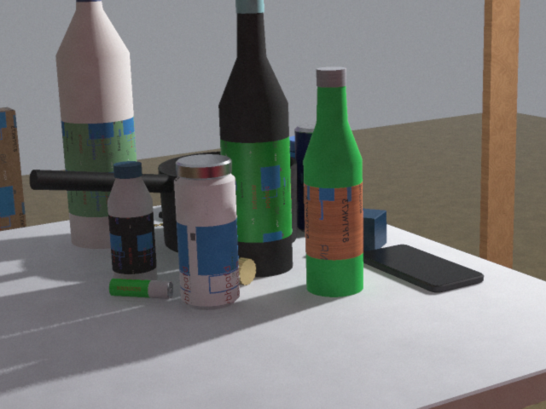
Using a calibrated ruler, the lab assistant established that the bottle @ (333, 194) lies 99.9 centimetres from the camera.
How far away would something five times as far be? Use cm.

It works out to 499.5 centimetres.

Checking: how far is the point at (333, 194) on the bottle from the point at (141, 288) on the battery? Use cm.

22.2 centimetres

